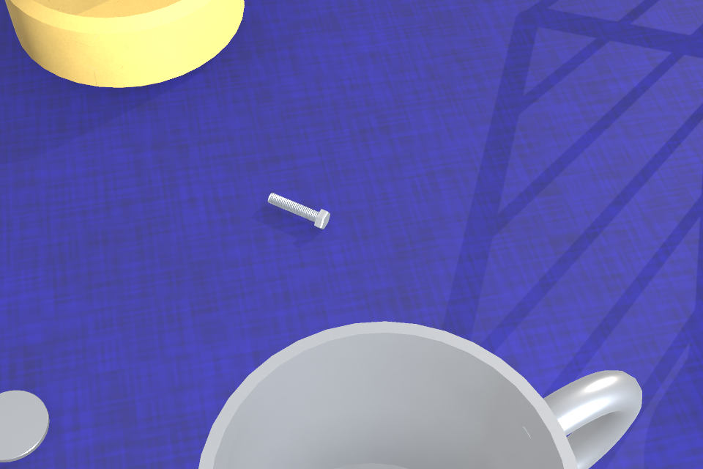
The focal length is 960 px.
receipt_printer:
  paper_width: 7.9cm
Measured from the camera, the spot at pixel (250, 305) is 32cm away.
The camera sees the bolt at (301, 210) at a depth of 34cm.
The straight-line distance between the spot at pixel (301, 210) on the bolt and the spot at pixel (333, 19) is 10cm.
